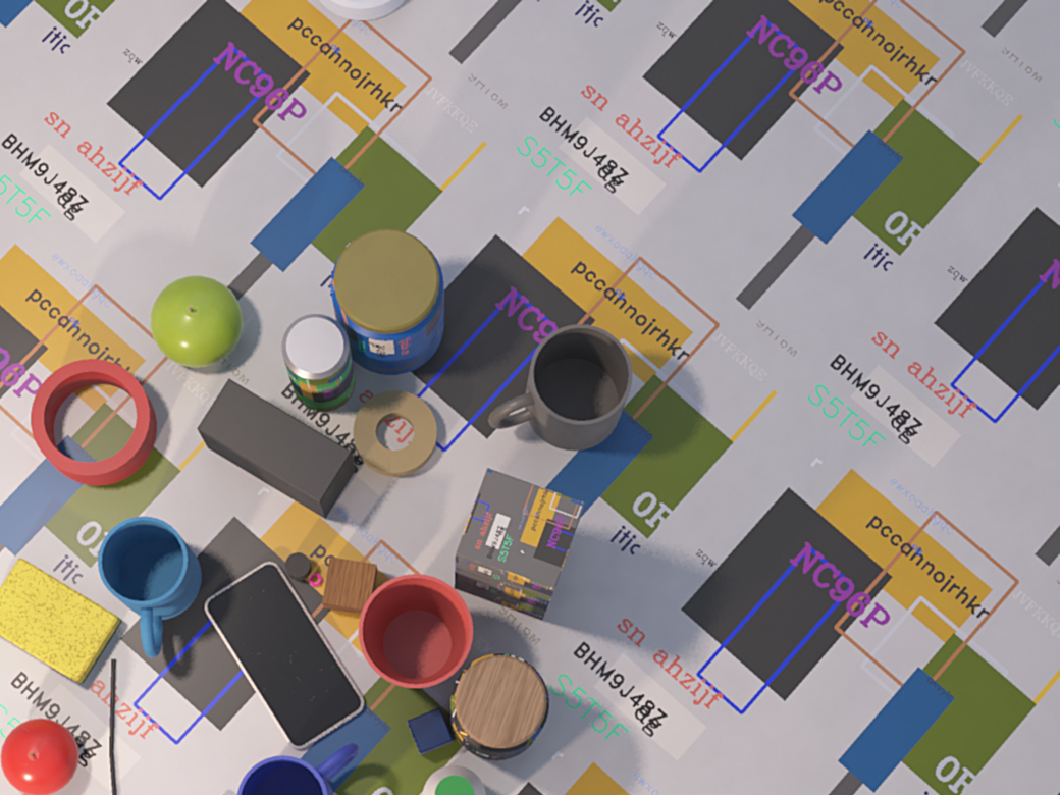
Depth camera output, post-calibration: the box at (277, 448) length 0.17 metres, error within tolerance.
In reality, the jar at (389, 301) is 0.12 metres wide.
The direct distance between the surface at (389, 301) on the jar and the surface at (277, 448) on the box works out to 0.2 metres.
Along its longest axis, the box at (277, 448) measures 0.17 metres.
